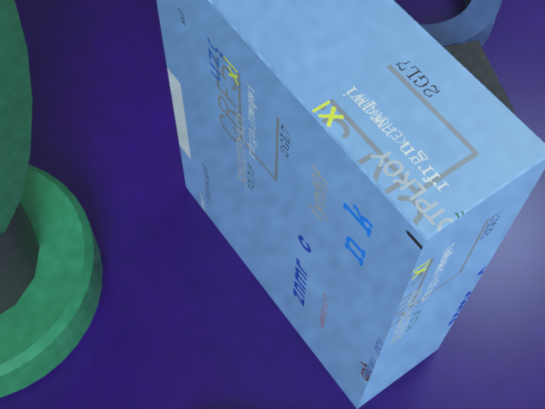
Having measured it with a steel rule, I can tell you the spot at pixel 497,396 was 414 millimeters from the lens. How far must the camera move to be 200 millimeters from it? 214 millimeters
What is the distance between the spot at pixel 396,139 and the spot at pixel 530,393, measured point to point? 221 millimeters
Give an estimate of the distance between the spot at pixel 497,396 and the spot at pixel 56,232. 250 millimeters
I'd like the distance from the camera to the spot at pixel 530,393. 415 millimeters
